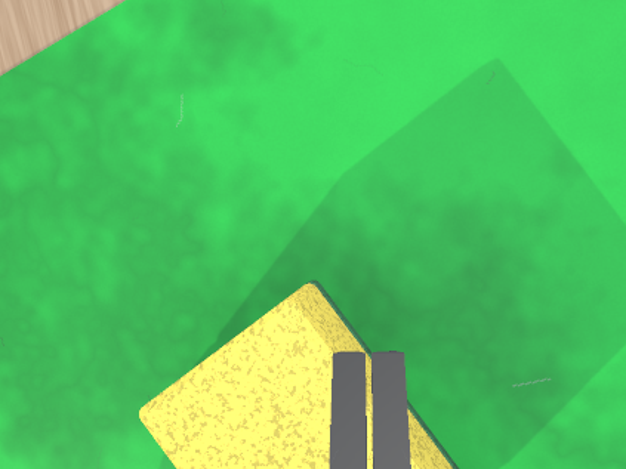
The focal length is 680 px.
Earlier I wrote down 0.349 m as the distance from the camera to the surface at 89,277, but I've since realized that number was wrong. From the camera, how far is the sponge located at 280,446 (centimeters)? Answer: 19.7
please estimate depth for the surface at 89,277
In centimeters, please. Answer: 24.9
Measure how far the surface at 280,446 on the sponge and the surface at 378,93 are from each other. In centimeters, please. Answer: 11.4
